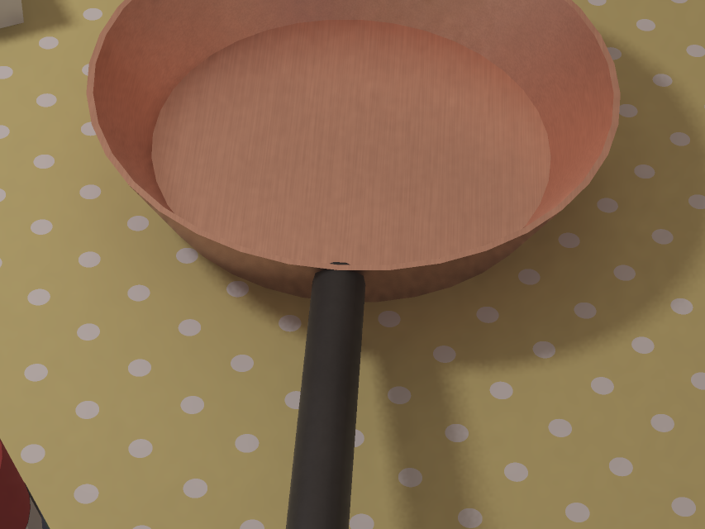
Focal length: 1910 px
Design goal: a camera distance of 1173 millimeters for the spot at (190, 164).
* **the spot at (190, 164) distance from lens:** 879 millimeters
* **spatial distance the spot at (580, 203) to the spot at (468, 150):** 59 millimeters
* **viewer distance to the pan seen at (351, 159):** 885 millimeters
